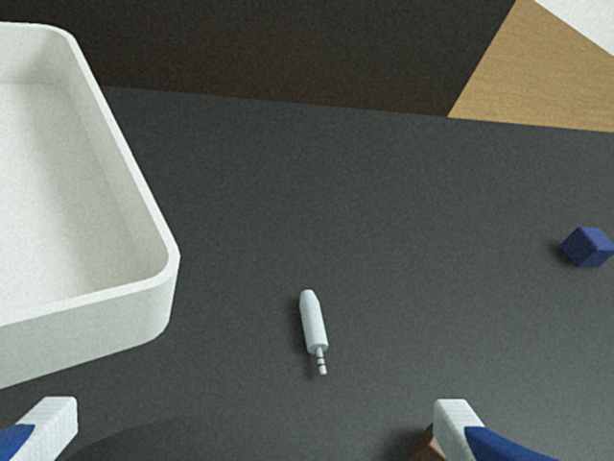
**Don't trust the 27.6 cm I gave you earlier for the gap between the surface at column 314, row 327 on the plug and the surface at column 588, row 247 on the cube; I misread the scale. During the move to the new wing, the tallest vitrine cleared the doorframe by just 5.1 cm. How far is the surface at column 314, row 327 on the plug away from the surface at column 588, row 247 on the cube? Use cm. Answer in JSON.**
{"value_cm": 24}

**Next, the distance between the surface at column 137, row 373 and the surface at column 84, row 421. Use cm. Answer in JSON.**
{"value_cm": 2.7}

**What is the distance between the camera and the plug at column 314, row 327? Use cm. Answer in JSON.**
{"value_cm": 23}

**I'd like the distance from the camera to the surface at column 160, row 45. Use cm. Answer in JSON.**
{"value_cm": 61.6}

